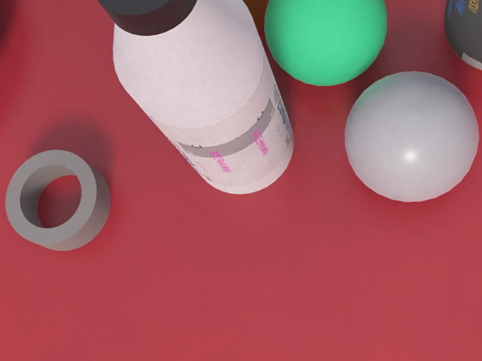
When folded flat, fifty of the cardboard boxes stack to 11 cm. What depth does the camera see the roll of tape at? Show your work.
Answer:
True size: about 5.1 cm
Endpoints: (12, 177), (104, 223)
Size in the image = sqrt((104 - 12)^2 + (223 - 177)^2) = 103 px
Focal length: about 730 px
Depth = focal length * true size / size in the image = 730 * 5.1 / 103 = 36.1 cm
